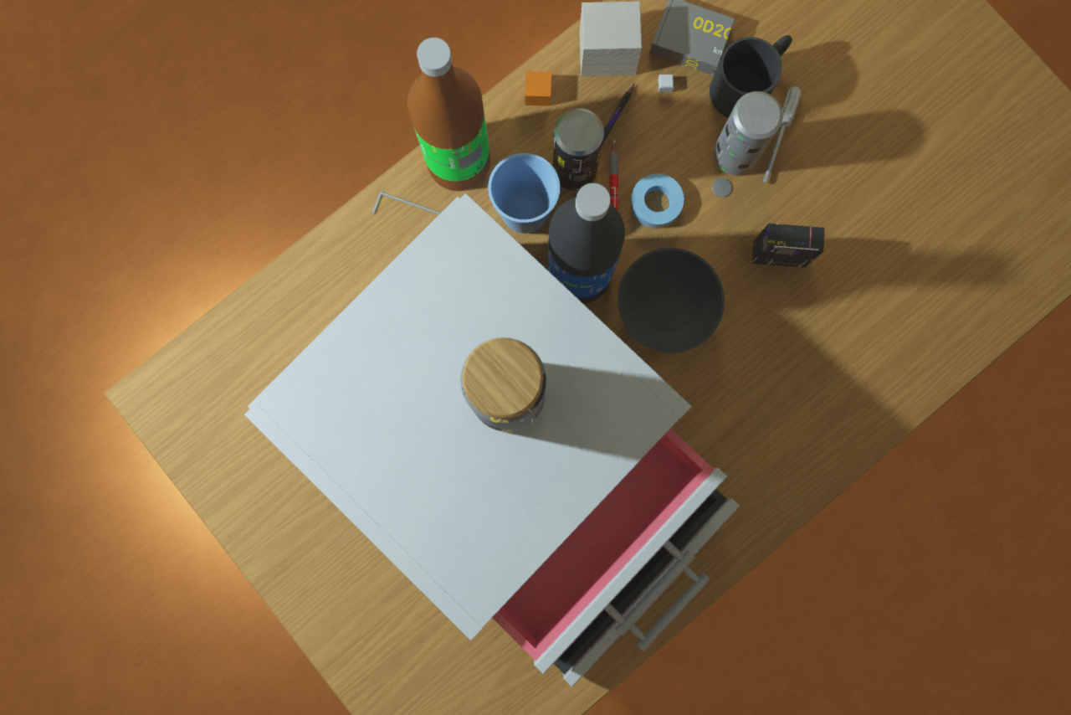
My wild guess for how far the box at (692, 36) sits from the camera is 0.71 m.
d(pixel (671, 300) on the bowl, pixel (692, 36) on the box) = 0.31 m
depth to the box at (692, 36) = 1.23 m
